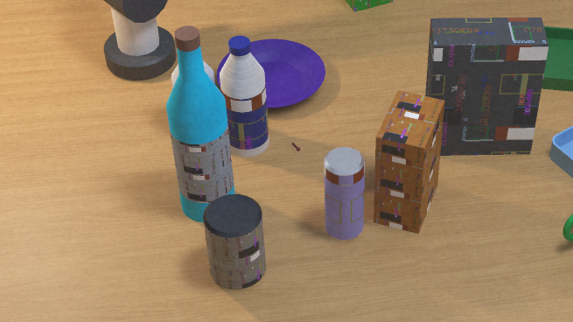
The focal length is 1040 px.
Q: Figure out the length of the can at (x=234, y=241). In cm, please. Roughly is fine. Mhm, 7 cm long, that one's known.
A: 7 cm
